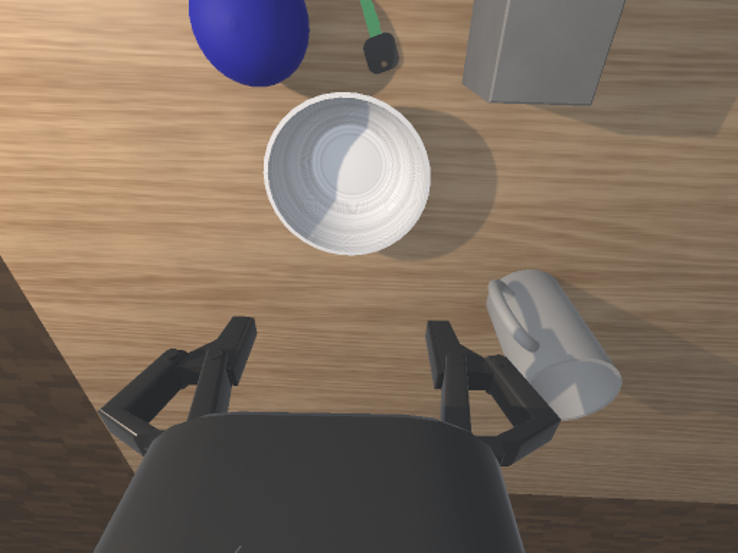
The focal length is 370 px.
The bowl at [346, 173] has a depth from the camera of 30cm.
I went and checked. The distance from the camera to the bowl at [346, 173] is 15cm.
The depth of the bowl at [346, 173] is 15cm.
